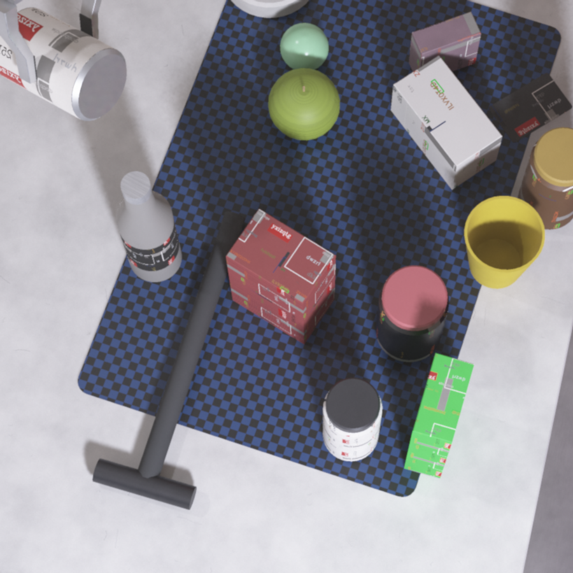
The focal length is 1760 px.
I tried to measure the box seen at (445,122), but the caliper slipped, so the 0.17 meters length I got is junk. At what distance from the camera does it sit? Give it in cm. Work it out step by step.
Real span ≈ 13.6 cm
Edges: (409, 74), (481, 168)
Span in the image = sqrt((481 - 409)^2 + (168 - 74)^2) = 118 px
Depth = focal length * real span / span in the image = 1760 * 13.6 / 118 = 202.8 cm
